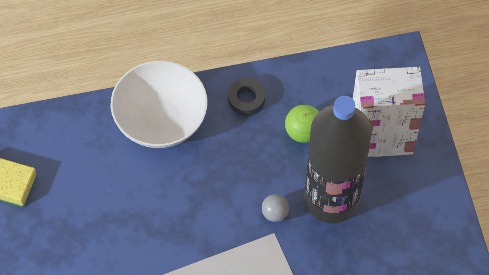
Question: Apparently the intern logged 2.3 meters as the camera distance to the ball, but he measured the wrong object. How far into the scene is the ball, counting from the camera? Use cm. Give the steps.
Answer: Real size ≈ 4.2 cm
Edge pixels: (265, 198), (284, 217)
Apparent size = √((284 - 265)² + (217 - 198)²) = 27 px
Focal length ≈ 1460 px
Distance from the camera = focal length · real size / apparent size = 1460 · 4.2 / 27 = 227.1 cm
